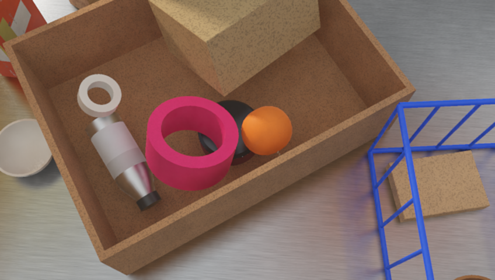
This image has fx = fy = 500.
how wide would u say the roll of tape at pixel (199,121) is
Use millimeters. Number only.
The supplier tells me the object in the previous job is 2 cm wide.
103
